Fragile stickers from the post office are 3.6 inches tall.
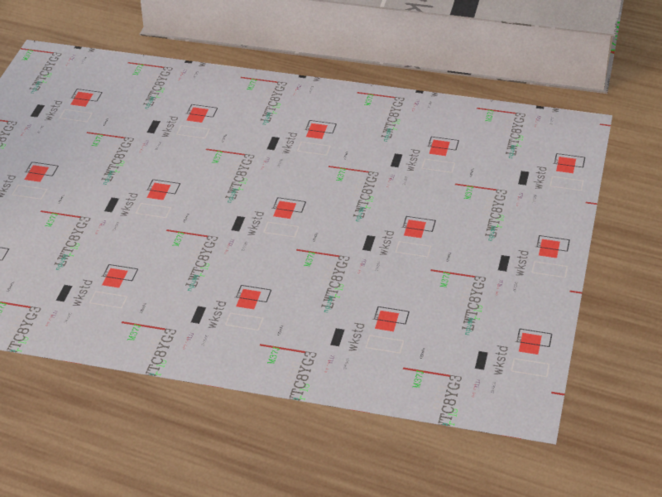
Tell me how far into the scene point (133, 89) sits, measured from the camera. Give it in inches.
29.3 inches
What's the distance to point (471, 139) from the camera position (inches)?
28 inches
